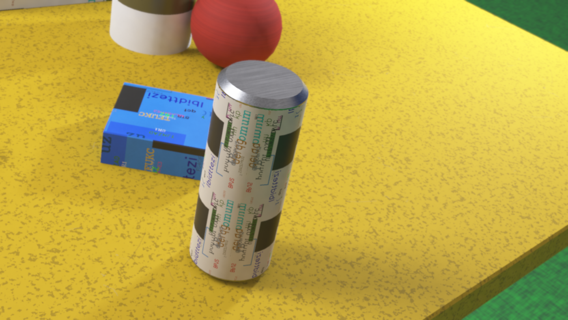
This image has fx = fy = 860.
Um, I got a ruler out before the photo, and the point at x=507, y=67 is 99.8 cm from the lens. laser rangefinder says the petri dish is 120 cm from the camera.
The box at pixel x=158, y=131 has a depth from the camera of 68.6 cm.
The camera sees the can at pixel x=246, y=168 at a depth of 54.3 cm.
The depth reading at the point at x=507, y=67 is 99.8 cm.
